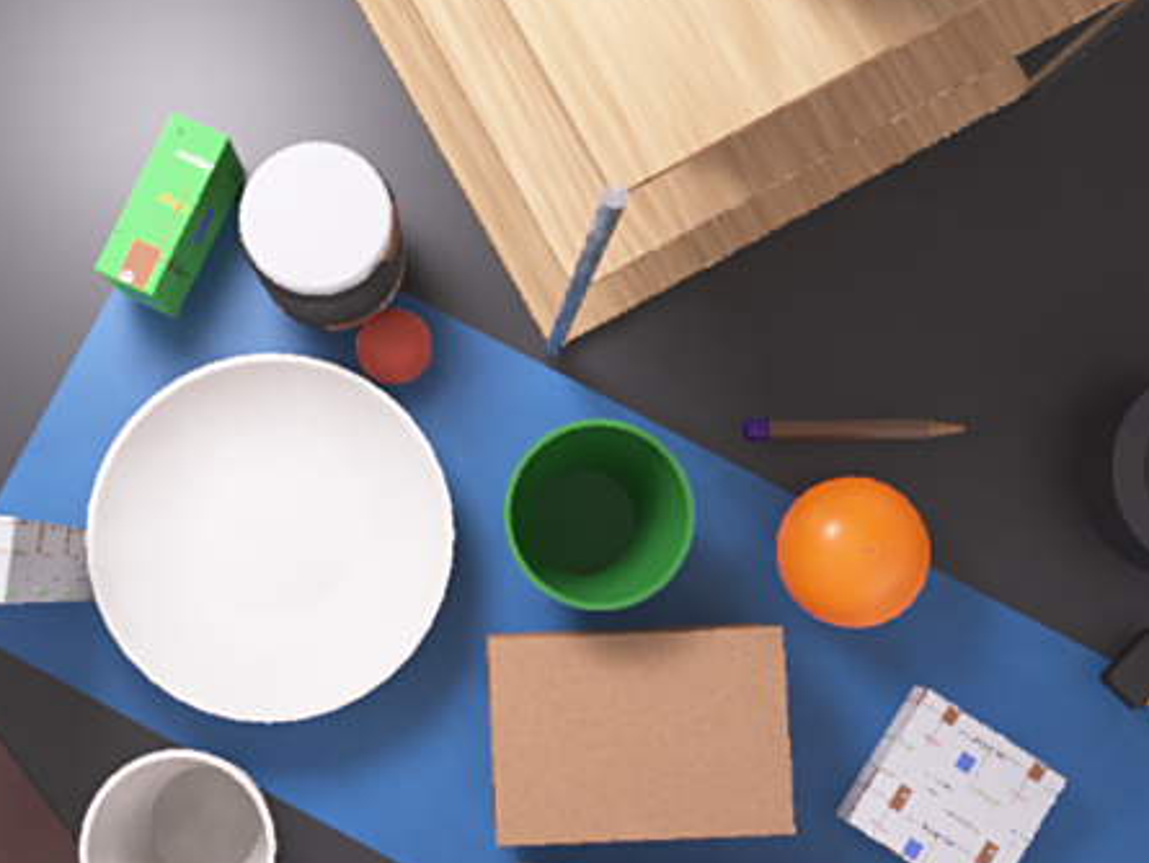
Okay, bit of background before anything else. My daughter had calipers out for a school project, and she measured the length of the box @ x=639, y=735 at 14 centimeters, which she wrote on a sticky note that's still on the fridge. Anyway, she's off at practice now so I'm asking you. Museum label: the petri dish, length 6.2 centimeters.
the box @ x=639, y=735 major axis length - 14 centimeters
